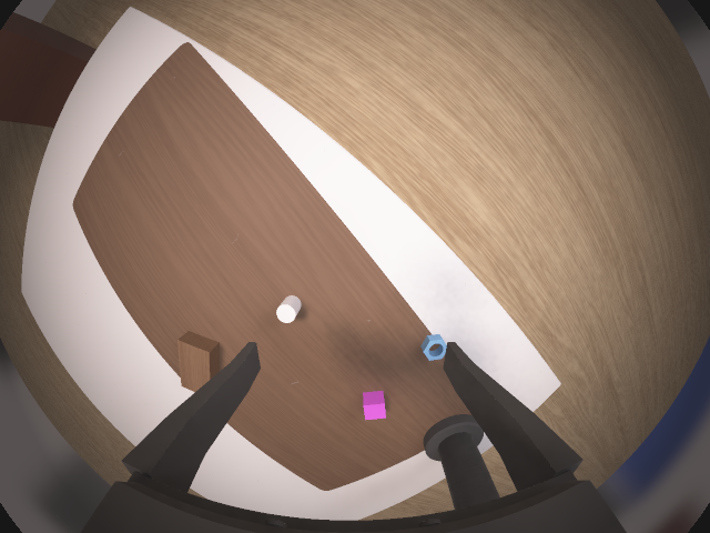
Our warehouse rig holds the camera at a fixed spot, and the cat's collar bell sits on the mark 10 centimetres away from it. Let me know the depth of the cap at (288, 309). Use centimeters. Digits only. 24.8
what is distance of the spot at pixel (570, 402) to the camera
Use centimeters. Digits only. 107.1
